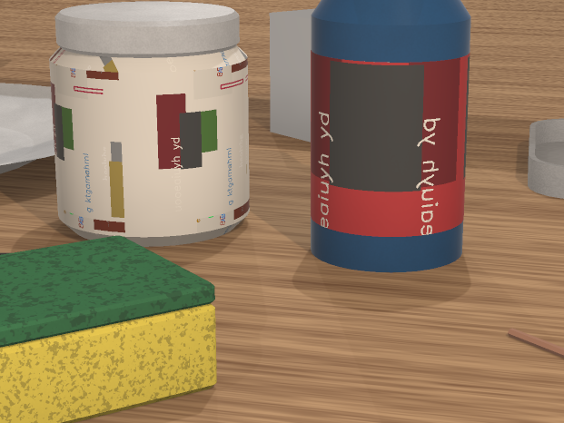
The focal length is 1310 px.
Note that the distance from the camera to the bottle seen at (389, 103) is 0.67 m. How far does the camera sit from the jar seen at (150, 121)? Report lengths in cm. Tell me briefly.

That's 71.5 cm.

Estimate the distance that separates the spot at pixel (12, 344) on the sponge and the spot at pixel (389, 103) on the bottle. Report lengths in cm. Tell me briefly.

I get 26 cm.

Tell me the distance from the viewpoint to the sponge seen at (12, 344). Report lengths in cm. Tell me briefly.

48.9 cm from the camera.

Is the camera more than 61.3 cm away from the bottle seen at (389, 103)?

yes

